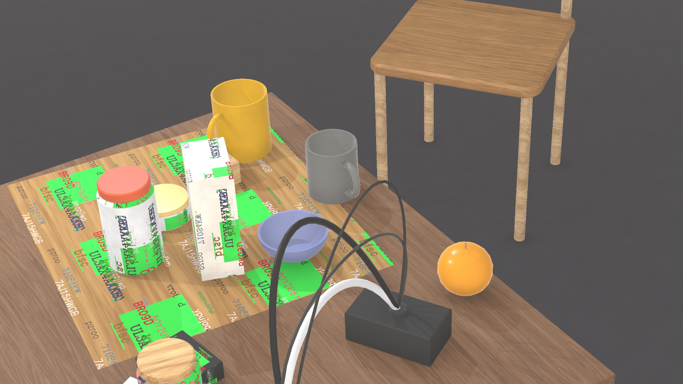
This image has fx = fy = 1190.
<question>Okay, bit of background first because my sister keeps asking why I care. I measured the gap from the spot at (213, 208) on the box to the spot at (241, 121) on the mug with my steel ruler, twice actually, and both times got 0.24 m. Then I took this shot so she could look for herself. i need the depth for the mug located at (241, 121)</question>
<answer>The camera is 1.5 m from the mug located at (241, 121).</answer>
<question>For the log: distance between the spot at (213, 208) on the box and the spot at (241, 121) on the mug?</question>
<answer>Straight line: 0.24 m.</answer>
